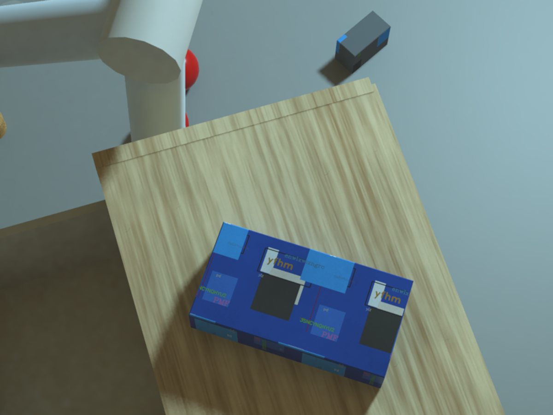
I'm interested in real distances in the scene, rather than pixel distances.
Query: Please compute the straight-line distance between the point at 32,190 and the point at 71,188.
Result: 5.6 cm
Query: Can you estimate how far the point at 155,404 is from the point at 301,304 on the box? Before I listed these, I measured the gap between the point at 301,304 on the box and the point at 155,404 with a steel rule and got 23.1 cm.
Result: 23.1 cm
